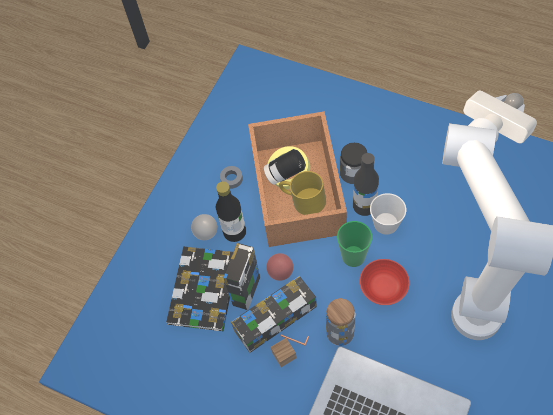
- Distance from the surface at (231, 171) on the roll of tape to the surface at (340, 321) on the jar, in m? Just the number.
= 0.56
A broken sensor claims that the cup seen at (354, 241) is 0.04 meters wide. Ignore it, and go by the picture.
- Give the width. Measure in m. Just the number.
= 0.08
